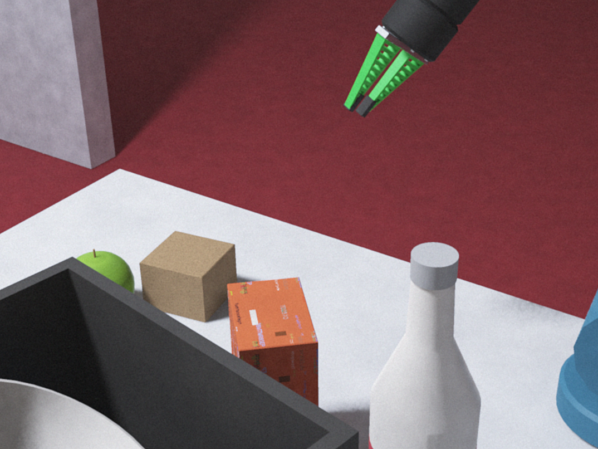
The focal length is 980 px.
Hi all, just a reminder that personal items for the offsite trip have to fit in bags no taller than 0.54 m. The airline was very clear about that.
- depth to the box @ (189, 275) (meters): 1.047
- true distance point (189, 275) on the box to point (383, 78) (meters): 0.303
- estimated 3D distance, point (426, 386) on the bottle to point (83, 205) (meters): 0.782
